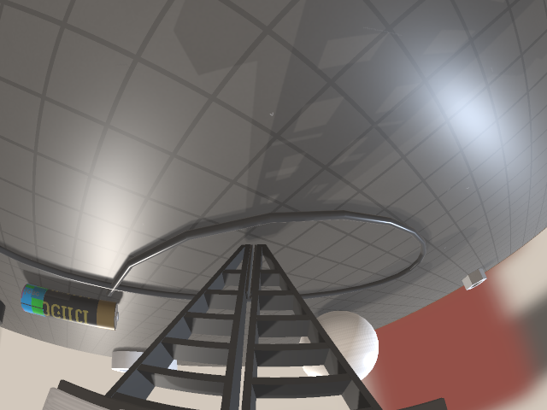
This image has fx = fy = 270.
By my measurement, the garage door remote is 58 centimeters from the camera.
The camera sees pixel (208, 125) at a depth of 6.2 centimeters.
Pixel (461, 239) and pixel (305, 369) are 15 centimeters apart.
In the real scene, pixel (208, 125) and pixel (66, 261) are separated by 10.3 centimeters, point to point.
